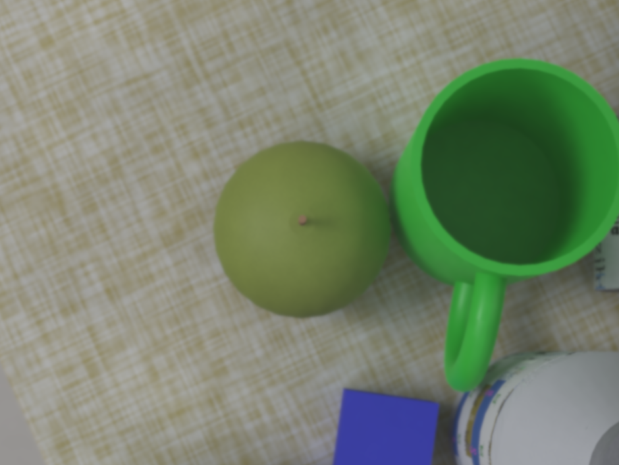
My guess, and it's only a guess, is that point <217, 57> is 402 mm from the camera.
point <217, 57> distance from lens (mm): 514
